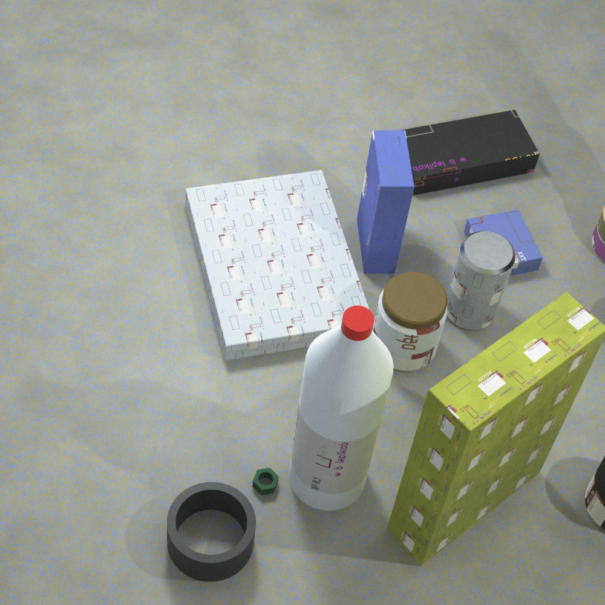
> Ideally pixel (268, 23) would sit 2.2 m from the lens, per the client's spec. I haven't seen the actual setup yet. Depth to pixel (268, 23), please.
1.9 m.
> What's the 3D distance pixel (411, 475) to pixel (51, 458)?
0.4 m.
